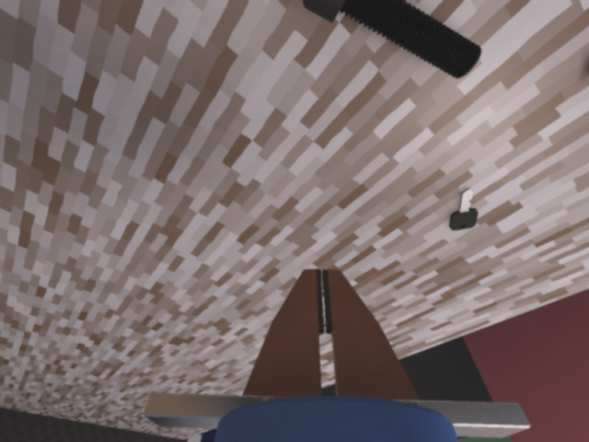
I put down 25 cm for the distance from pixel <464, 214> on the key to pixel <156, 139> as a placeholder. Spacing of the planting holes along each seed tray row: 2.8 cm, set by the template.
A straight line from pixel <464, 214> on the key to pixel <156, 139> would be 23.5 cm long.
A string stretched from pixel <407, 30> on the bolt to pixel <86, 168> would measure 22.2 cm.
